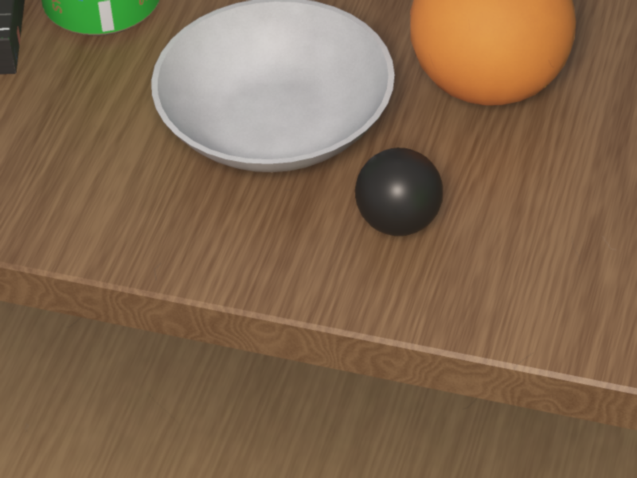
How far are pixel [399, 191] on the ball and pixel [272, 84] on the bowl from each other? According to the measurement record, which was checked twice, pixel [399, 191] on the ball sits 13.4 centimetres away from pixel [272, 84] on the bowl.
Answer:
13.4 centimetres
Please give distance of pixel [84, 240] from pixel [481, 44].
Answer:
21.8 centimetres
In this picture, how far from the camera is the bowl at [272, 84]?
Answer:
107.4 centimetres
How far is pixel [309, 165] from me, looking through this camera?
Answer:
100.9 centimetres
